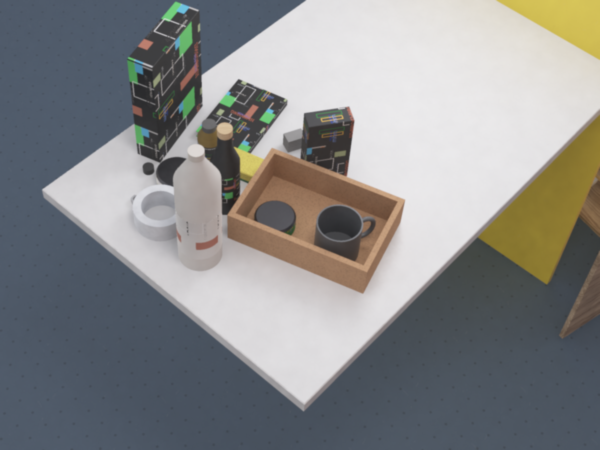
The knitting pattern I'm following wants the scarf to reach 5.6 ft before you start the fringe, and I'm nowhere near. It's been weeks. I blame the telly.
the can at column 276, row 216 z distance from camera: 6.9 ft.
